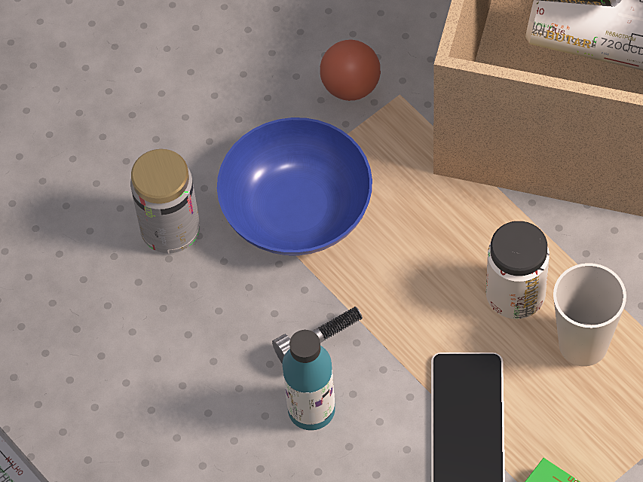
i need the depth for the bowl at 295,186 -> 260 centimeters
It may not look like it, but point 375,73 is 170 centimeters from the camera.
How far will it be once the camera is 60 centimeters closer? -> 110 centimeters
